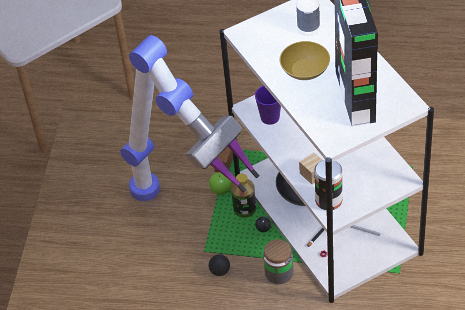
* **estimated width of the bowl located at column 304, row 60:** 0.12 m
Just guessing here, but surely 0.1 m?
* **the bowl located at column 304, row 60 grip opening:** 0.12 m
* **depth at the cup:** 3.24 m
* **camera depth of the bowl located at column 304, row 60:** 3.06 m
